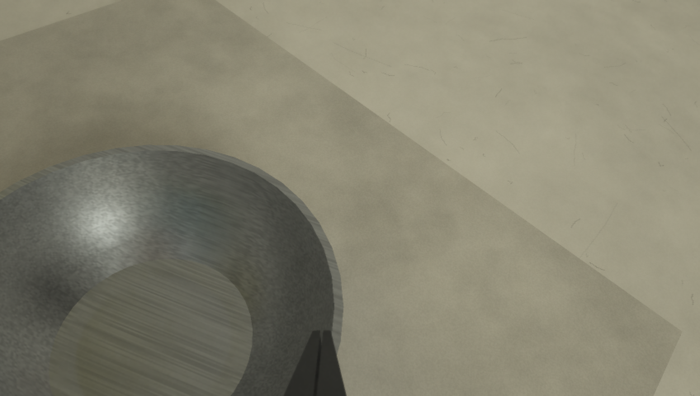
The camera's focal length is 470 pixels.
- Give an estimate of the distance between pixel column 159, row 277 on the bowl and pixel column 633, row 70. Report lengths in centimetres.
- 34.3 centimeters.
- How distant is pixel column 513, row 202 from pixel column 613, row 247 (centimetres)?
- 5.3 centimeters.
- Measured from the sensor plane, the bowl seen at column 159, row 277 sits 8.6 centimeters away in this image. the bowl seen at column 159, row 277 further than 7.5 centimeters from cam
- Yep.
